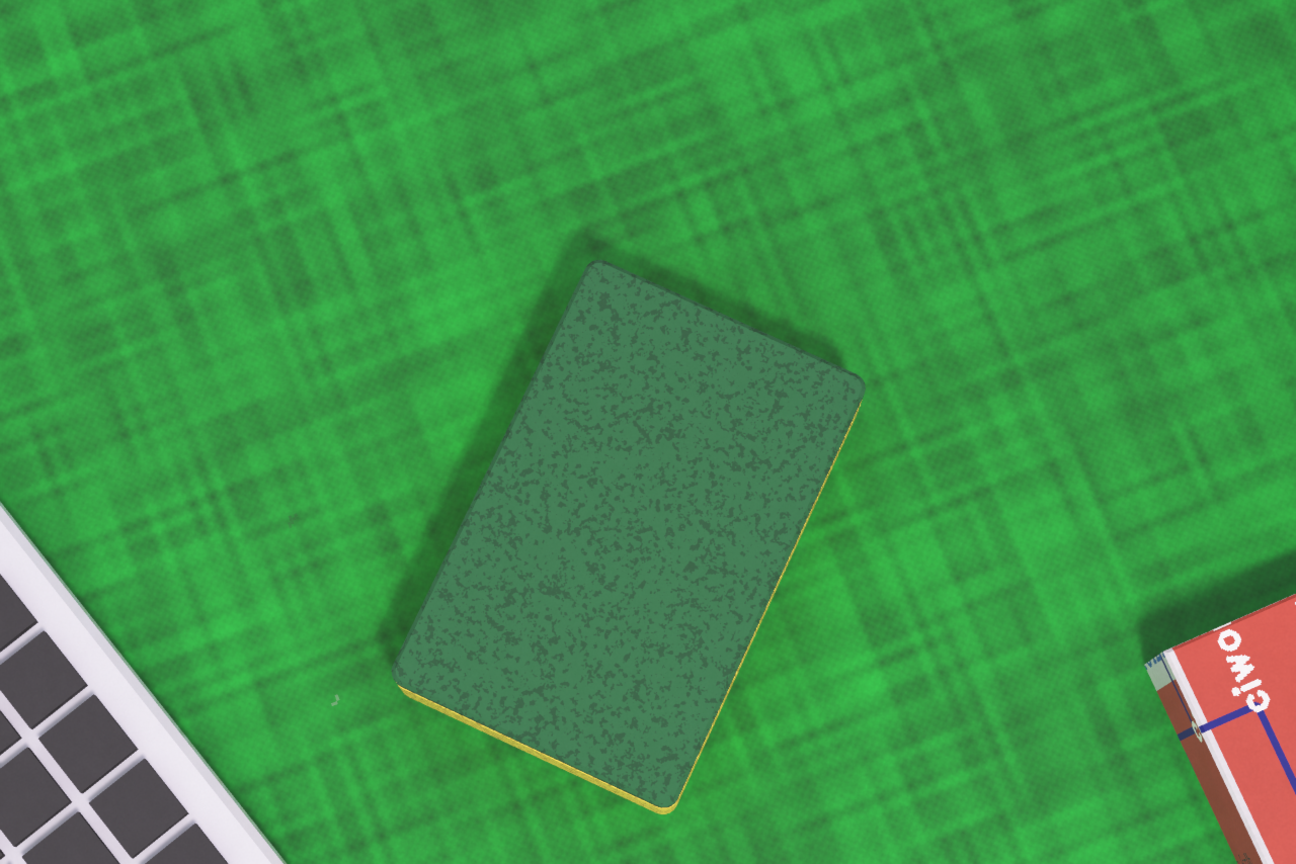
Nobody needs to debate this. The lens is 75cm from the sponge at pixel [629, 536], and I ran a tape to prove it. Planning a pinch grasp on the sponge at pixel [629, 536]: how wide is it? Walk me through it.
Distance from the camera ≈ 75.0 cm (your figure)
Edge pixels: (487, 469), (770, 600)
Span in pixels = √((770 − 487)² + (600 − 469)²) = 312 px
Focal length ≈ 2860 px
True span = distance from the camera × span in pixels / focal length = 75.0 × 312 / 2860 = 8.2 cm
